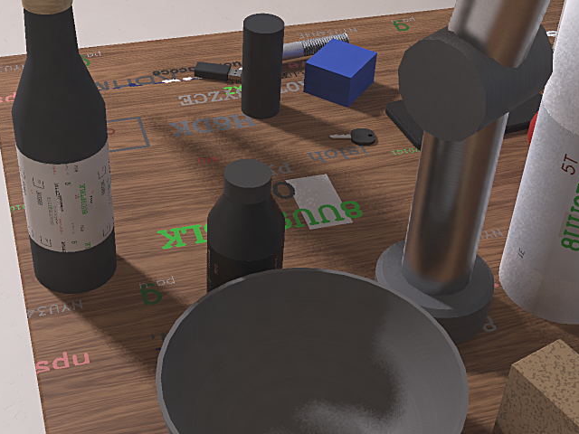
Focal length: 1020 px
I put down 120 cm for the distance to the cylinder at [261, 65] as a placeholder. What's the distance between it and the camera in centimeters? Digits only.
87
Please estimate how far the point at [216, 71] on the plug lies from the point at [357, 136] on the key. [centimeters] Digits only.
15.5
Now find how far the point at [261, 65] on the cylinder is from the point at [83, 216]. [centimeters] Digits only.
25.6
